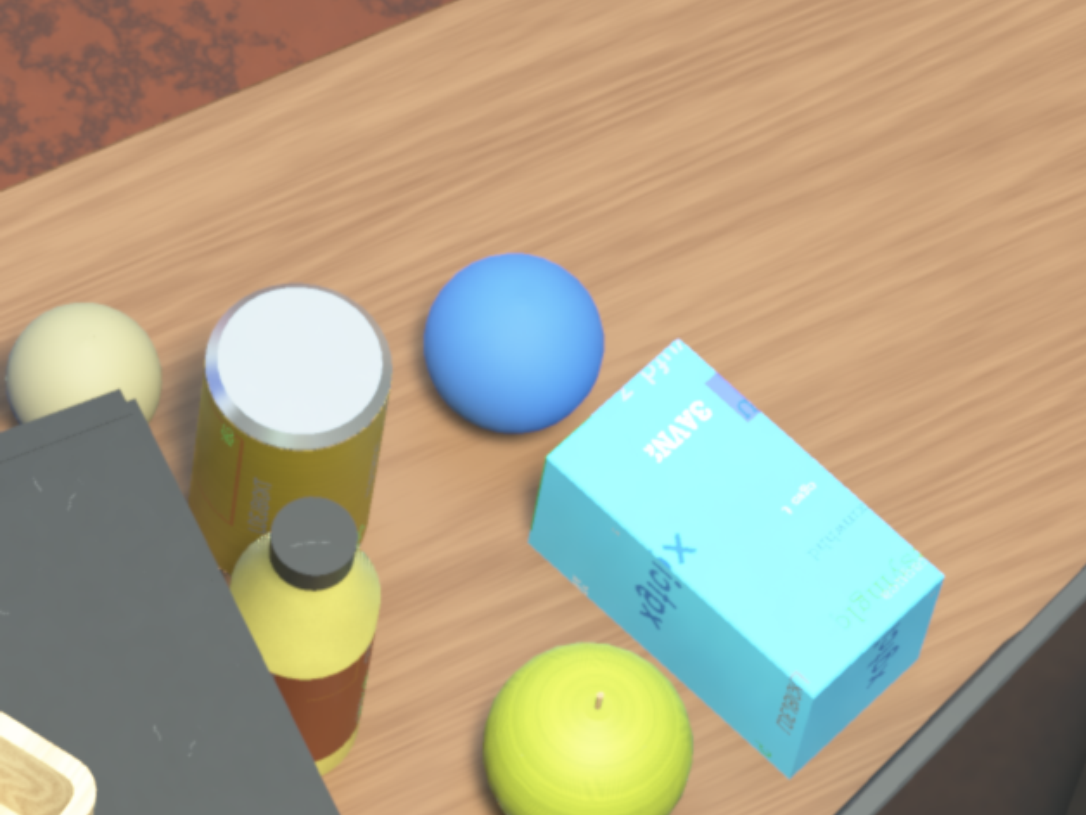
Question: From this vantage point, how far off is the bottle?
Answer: Around 2.71 m

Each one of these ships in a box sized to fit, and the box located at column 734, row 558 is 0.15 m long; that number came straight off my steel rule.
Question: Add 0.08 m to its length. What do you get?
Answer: 0.23 m

